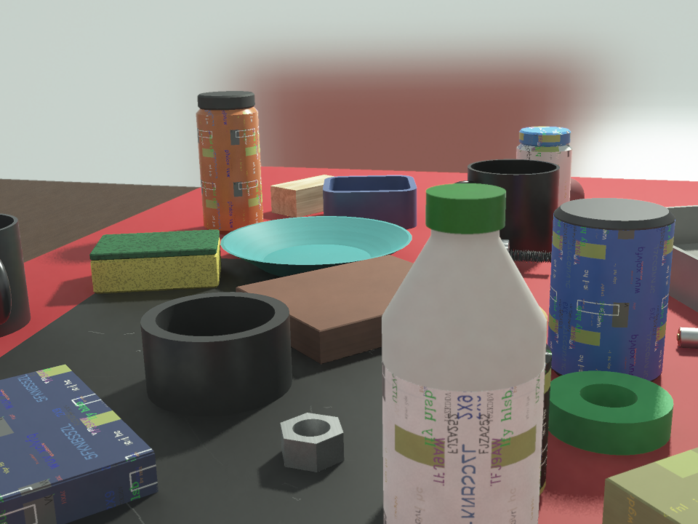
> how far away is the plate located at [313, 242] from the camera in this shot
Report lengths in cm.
88.7
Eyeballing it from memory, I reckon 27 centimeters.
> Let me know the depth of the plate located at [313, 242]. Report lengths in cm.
88.7
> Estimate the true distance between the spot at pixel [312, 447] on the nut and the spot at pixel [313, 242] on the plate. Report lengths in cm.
45.3
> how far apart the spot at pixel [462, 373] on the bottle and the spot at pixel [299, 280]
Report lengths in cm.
39.6
